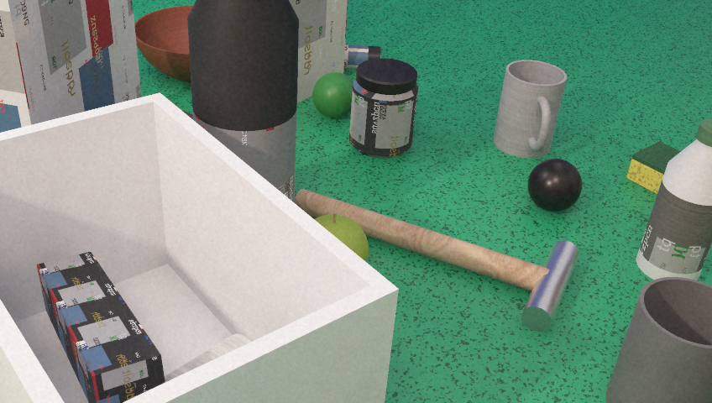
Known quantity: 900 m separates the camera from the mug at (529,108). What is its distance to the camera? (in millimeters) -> I think there's been a mix-up: it looks like 905 mm, not 900 m.
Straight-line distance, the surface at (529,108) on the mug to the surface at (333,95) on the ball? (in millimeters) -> ~233 mm
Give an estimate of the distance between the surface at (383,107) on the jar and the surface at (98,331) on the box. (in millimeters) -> ~454 mm
